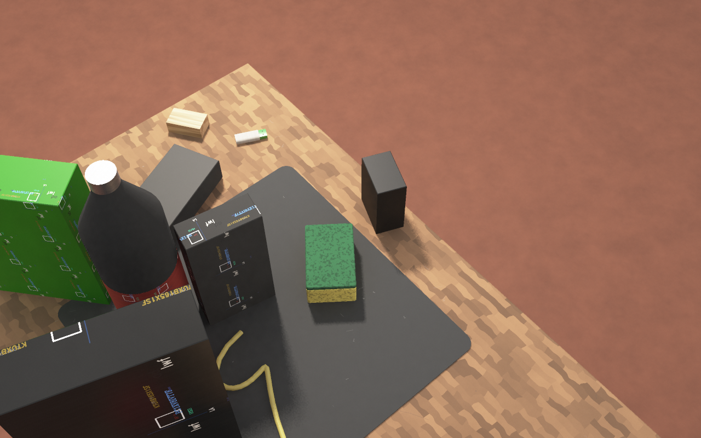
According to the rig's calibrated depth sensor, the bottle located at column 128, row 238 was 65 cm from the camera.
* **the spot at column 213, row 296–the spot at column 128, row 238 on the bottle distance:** 16.2 cm
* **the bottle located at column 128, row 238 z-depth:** 65 cm
